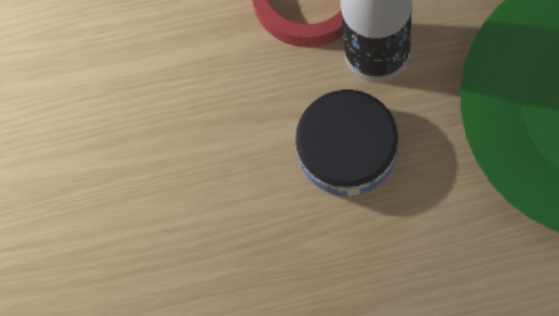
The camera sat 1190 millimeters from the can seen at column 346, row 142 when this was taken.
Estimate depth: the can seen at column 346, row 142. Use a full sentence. The depth of the can seen at column 346, row 142 is 1190 millimeters.
